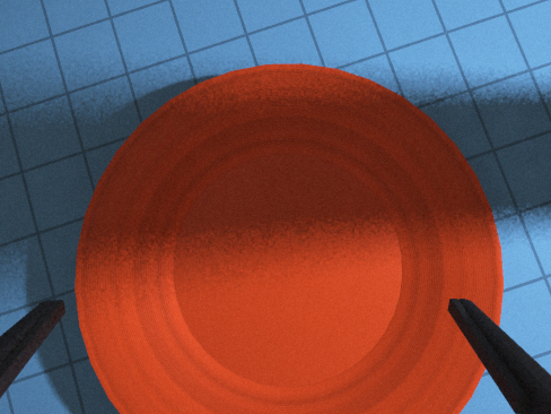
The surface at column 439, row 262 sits 24.1cm from the camera.
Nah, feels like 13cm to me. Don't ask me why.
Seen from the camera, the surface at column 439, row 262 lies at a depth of 24.1cm.
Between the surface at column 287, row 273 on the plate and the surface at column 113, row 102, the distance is 15.4cm.
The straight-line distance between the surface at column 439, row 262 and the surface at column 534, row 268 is 6cm.
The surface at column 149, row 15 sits 27.3cm from the camera.
